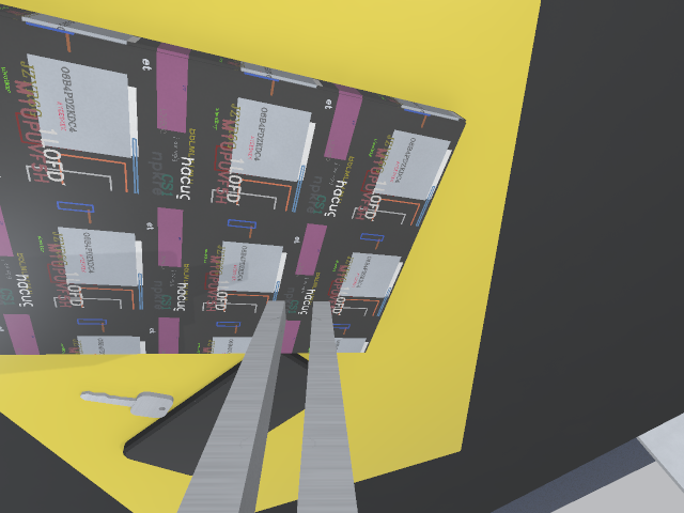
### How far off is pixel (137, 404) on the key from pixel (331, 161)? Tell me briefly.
About 199 millimeters, straight-line.

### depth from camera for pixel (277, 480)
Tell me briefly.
Around 349 millimeters.

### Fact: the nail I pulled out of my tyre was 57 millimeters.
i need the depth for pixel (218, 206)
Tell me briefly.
Roughly 160 millimeters from the viewpoint.

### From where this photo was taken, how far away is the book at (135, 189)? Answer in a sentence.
It's 148 millimeters away.

